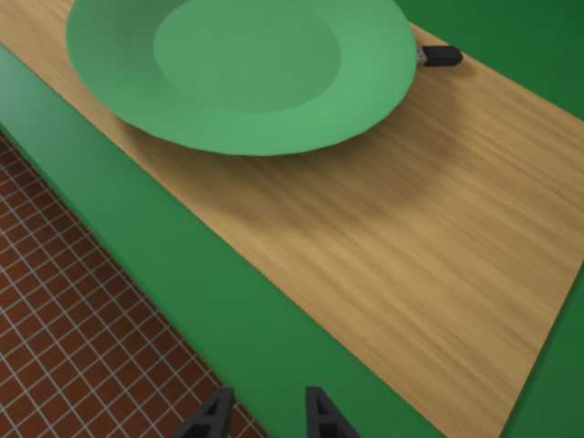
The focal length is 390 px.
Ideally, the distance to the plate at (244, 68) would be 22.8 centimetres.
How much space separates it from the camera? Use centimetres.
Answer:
28.2
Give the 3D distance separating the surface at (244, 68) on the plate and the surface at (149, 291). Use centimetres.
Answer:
17.4
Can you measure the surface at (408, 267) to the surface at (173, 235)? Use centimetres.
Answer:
13.4
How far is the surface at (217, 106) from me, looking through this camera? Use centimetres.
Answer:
26
